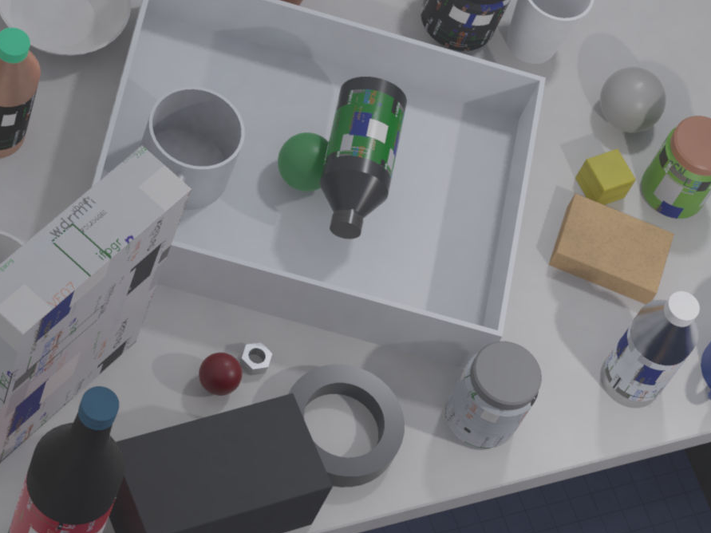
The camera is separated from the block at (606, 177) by 2.63 m.
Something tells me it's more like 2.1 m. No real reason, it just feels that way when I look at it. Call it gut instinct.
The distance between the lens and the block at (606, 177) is 2.63 m.
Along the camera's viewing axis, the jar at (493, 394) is 2.41 m out.
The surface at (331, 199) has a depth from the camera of 2.5 m.
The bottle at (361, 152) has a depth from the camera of 2.5 m.
